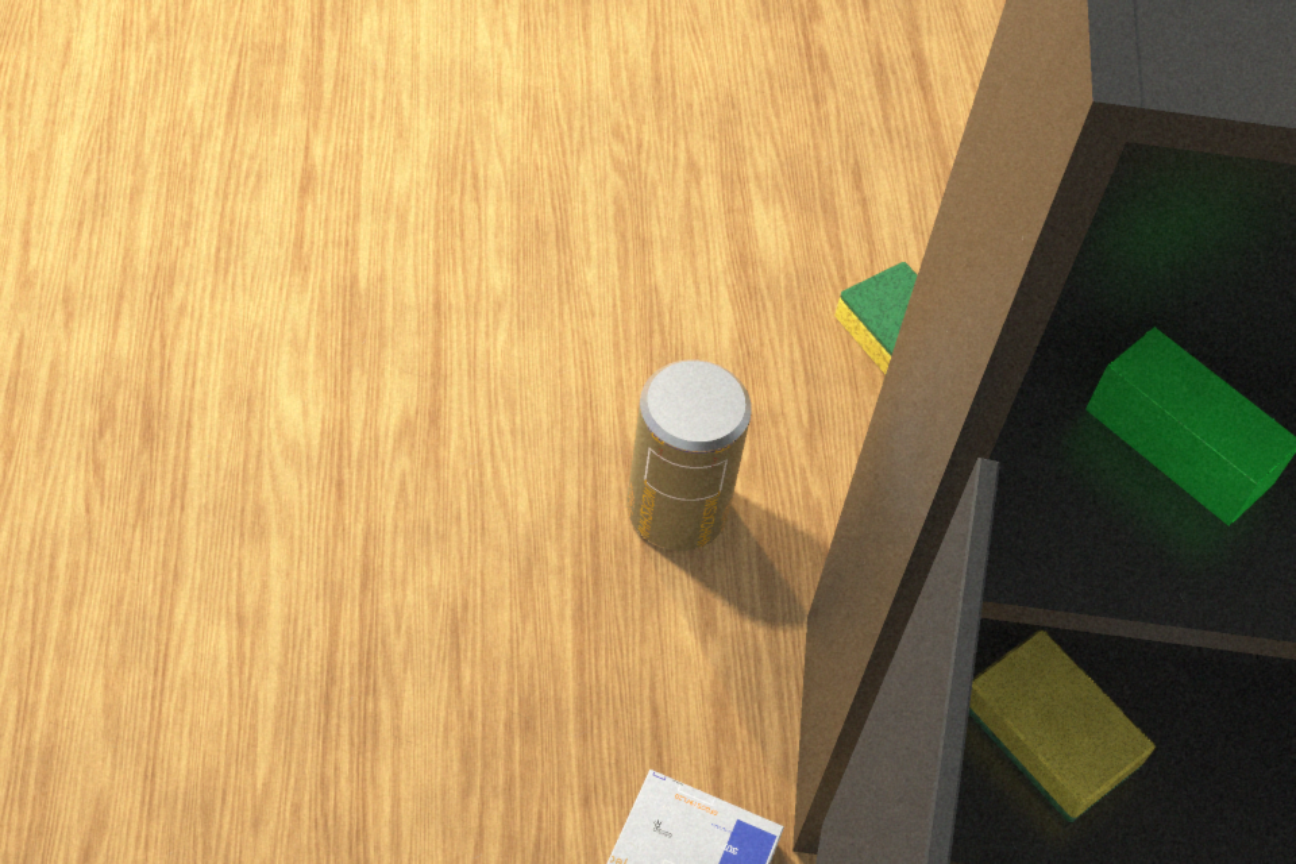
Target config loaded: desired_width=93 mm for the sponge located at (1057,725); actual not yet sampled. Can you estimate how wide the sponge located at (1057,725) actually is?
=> 67 mm
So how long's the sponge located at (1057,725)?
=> 96 mm
